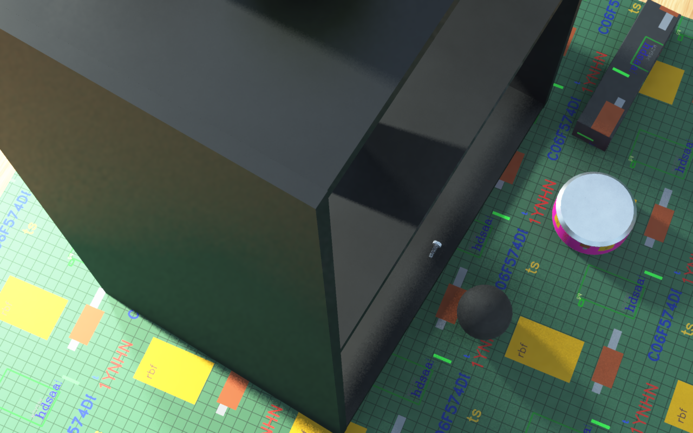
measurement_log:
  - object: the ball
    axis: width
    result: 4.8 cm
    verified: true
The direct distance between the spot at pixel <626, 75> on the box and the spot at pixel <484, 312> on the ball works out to 27.9 cm.
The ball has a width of 4.8 cm.
